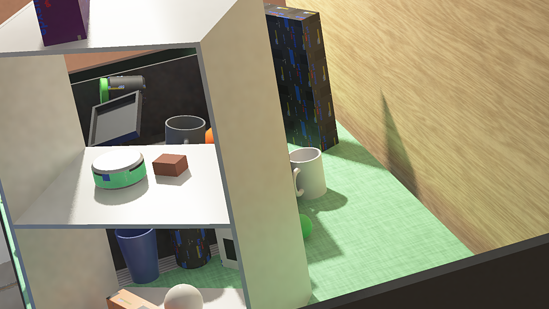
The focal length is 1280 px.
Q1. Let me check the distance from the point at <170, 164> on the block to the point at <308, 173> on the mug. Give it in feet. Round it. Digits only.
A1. 2

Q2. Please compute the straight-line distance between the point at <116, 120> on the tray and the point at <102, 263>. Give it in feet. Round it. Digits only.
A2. 2

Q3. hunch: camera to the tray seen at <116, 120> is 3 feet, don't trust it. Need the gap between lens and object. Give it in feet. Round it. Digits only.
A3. 9

